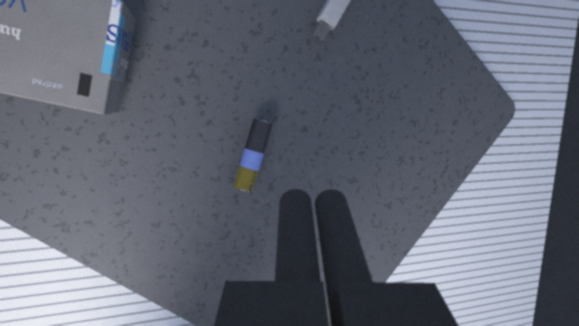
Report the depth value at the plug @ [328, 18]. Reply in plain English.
The camera sees the plug @ [328, 18] at a depth of 0.306 m.
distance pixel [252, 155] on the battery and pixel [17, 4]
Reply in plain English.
Measured point to point, pixel [252, 155] on the battery and pixel [17, 4] are 0.188 m apart.
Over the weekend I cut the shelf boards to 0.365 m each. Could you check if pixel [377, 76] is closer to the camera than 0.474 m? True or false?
True
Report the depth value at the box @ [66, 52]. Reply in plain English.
The range from the camera to the box @ [66, 52] is 0.221 m.
